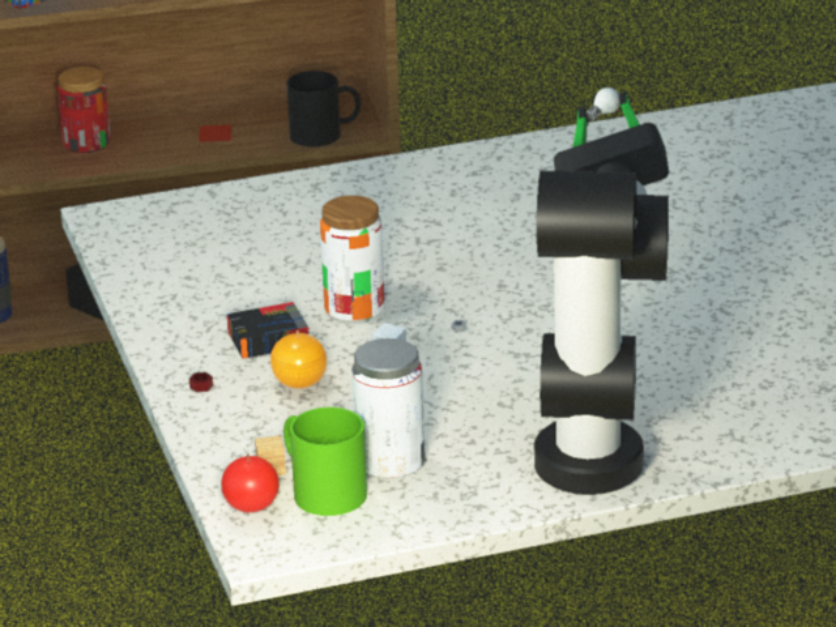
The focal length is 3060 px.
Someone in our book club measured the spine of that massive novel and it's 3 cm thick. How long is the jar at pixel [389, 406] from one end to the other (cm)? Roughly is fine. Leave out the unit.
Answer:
16
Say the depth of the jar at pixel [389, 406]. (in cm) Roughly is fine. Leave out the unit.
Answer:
351
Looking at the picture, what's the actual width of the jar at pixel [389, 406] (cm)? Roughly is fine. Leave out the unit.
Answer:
8
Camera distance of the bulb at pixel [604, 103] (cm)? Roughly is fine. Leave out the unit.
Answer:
366
